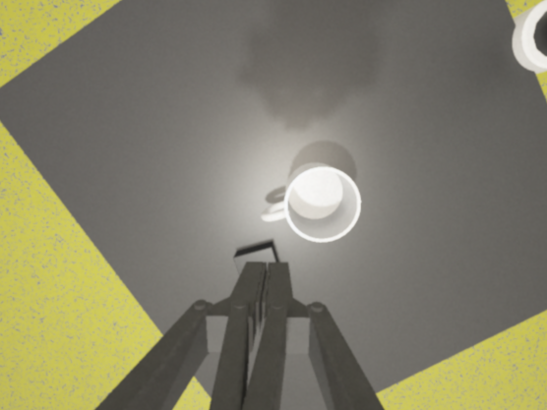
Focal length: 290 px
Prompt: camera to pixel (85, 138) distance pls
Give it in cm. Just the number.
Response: 45.1

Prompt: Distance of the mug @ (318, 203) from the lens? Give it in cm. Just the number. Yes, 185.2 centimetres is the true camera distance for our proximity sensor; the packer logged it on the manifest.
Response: 44.6

